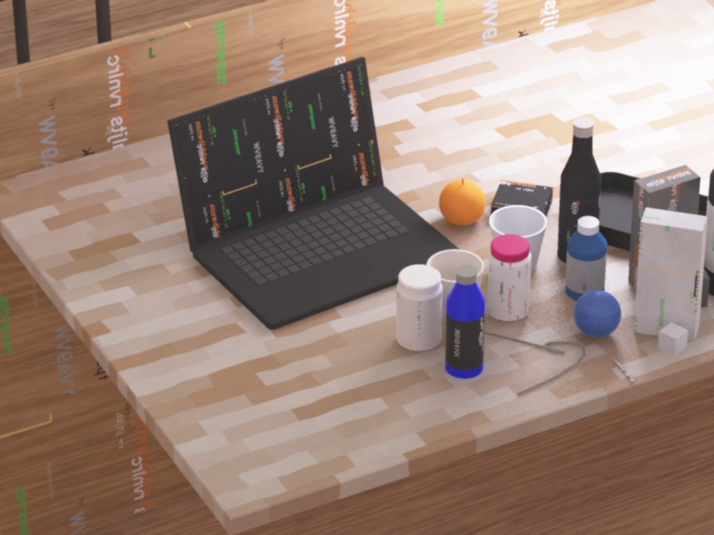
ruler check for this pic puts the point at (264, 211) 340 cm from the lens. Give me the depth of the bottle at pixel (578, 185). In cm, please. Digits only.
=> 329
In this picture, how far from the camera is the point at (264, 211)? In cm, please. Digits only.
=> 340
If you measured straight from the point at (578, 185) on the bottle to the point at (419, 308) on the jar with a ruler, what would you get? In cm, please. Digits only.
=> 25
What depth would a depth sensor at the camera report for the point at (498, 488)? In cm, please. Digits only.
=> 393
